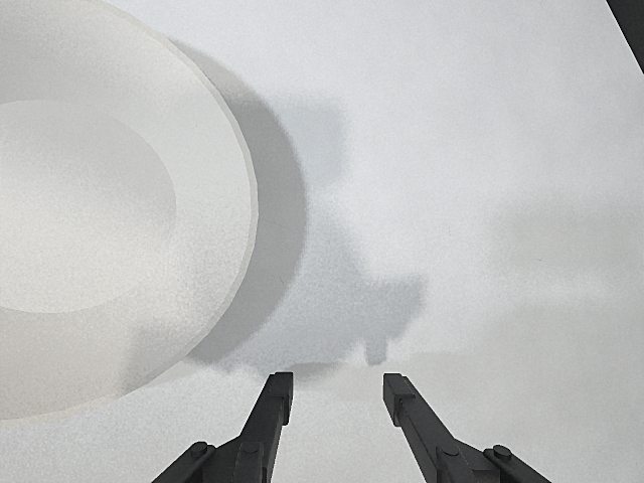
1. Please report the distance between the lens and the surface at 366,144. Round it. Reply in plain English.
0.17 m, roughly.
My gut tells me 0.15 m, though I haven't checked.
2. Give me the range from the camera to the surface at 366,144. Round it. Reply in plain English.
About 0.17 m from the camera.
